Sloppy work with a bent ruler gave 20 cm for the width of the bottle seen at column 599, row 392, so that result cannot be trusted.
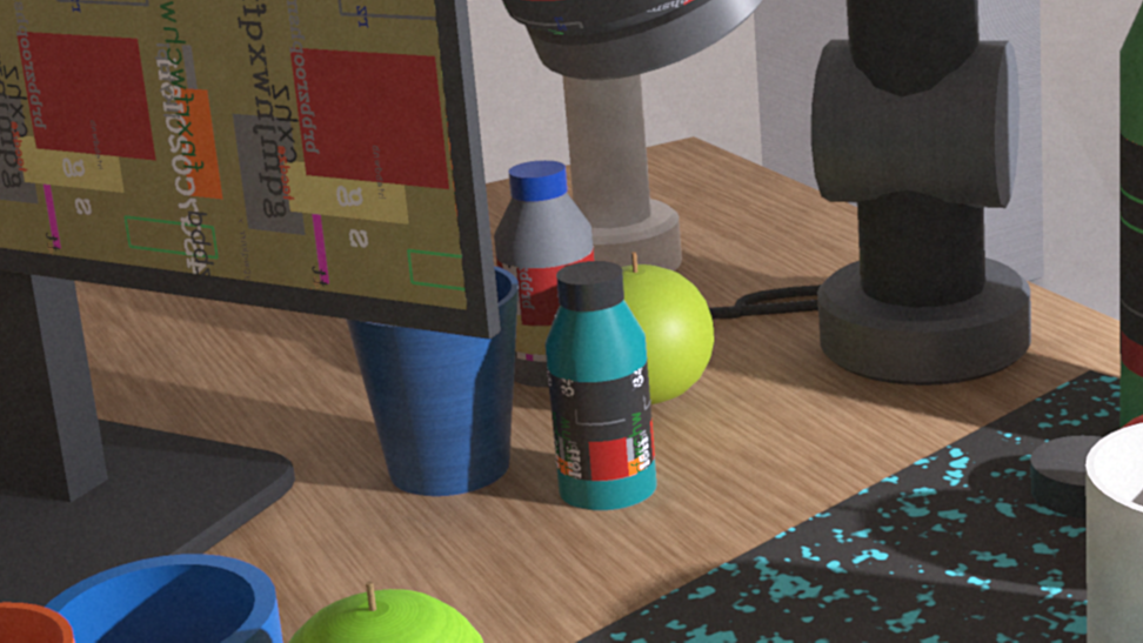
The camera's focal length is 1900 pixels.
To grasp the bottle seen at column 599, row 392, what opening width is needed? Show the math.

Distance from the camera ~ 85.7 cm
Edge pixels: (550, 389), (648, 381)
Apparent size = sqrt((648 - 550)**2 + (389 - 381)**2) = 98 px
Actual size = distance from the camera * apparent size / focal length = 85.7 * 98 / 1900 = 4.4 cm
